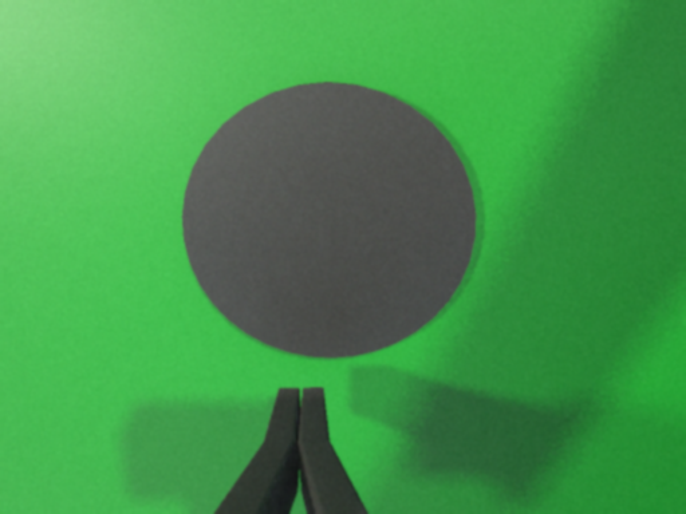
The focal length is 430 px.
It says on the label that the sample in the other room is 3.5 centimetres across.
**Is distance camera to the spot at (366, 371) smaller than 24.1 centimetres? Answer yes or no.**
yes

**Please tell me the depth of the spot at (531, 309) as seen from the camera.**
approx. 15.7 centimetres

